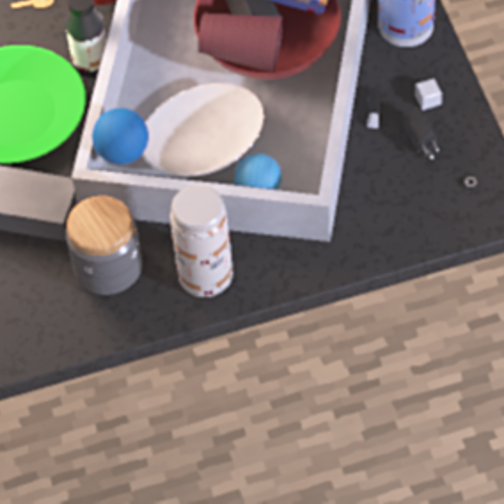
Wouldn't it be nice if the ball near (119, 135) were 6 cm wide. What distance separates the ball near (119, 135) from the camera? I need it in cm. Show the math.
Real size ~ 6.3 cm
Edge pixels: (93, 136), (148, 136)
Size in the image = 148 - 93 = 55 px
Focal length ~ 2020 px
Depth = focal length * real size / size in the image = 2020 * 6.3 / 55 = 231.4 cm
